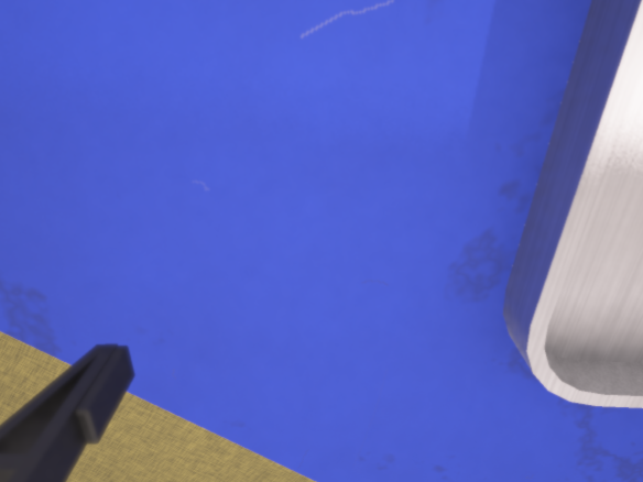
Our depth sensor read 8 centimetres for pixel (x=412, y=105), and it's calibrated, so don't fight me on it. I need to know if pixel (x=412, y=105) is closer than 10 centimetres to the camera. yes
